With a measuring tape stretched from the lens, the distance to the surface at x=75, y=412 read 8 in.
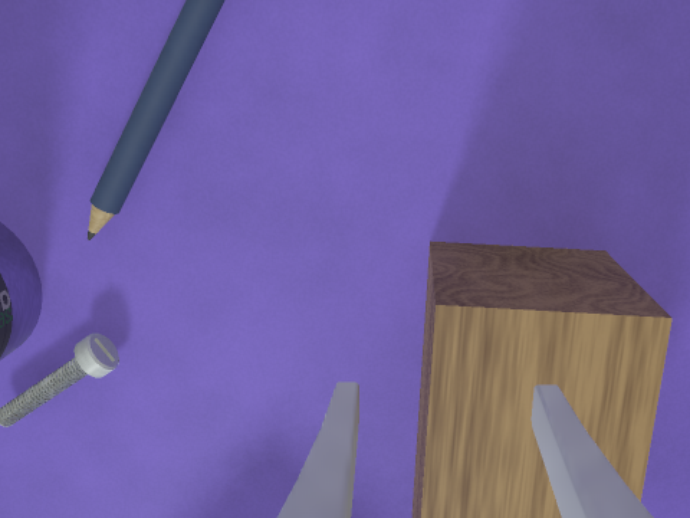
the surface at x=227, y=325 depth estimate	8 in.
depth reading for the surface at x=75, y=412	8 in.
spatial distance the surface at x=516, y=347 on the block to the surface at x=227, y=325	3 in.
